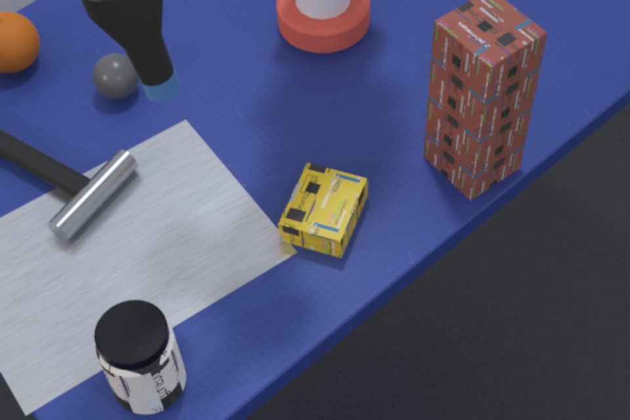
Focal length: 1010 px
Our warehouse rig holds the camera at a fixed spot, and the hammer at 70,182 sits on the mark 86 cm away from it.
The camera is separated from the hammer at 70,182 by 86 cm.
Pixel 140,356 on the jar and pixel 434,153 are 32.1 cm apart.
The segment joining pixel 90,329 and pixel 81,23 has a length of 35.2 cm.
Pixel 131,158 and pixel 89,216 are 6.3 cm apart.
